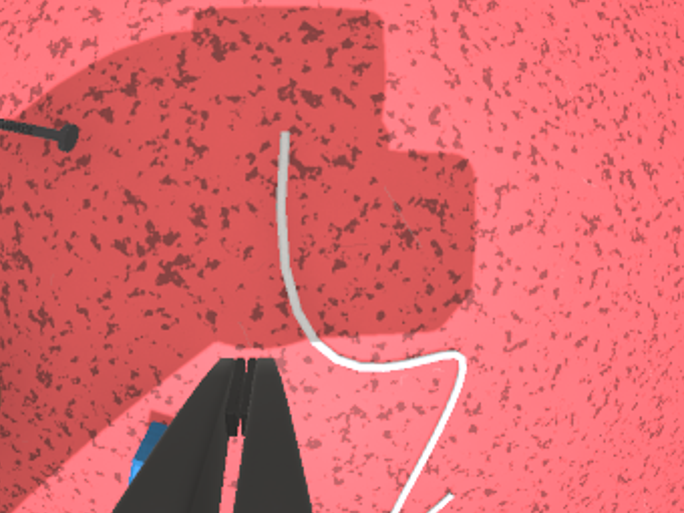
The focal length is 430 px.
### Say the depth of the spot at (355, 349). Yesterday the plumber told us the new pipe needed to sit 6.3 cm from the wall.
Around 14.4 cm

